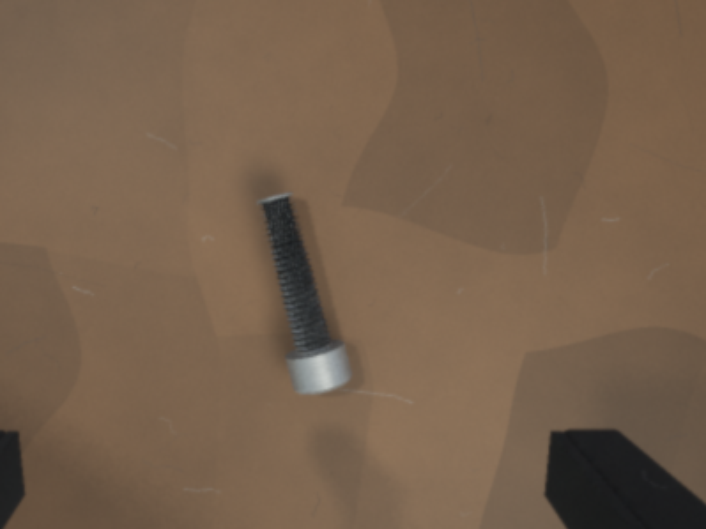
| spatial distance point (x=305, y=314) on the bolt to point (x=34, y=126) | 4.1 inches. |
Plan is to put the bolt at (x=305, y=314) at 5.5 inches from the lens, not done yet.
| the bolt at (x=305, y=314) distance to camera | 8 inches. |
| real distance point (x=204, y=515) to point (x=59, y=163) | 4.9 inches. |
